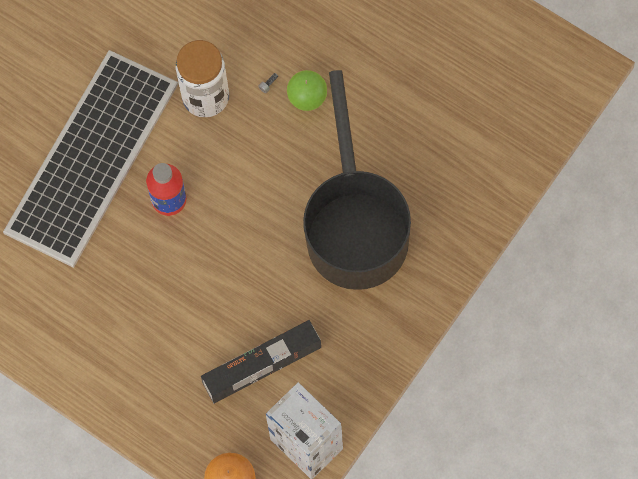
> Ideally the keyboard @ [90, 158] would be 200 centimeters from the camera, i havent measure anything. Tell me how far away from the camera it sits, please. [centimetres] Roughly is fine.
393 centimeters
